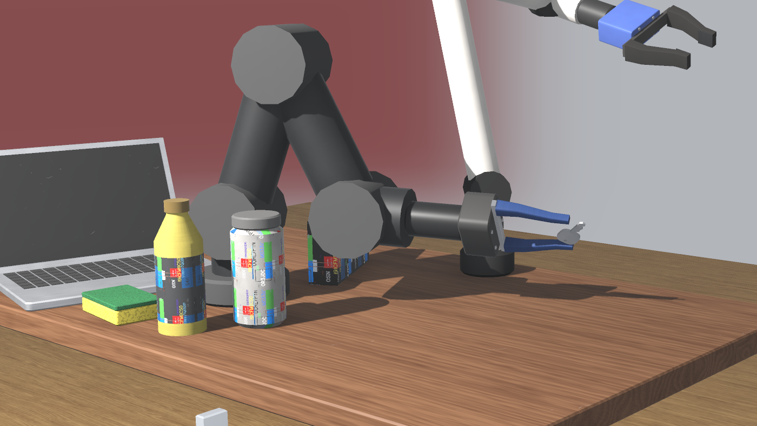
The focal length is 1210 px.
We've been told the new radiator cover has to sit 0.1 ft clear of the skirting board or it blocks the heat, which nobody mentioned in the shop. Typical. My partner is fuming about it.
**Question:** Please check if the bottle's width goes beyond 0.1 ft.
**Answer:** Yes.

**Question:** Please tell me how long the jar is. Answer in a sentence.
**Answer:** I'd say 0.5 ft.

